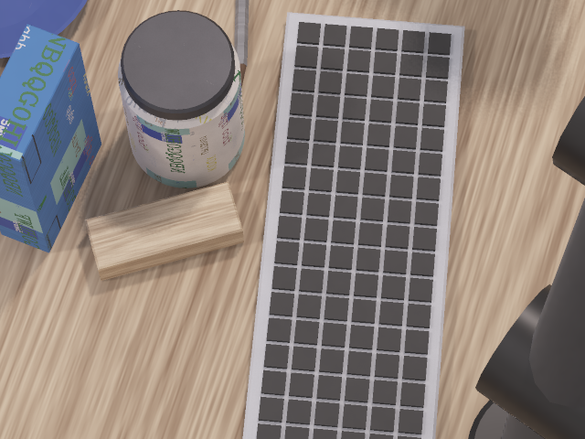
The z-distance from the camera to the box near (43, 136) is 1.4 m.
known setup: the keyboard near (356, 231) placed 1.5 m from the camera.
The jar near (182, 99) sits 1.4 m from the camera.
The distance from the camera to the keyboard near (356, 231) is 1.5 m.
